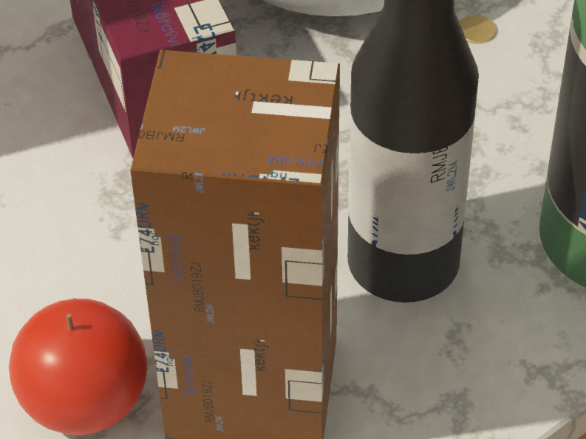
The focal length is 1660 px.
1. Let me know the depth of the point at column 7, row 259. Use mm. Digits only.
889
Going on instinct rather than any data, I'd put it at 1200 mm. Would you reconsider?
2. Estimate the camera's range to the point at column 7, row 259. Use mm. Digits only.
889
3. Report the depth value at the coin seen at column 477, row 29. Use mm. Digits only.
996
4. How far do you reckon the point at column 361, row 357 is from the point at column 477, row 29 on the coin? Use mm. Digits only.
251
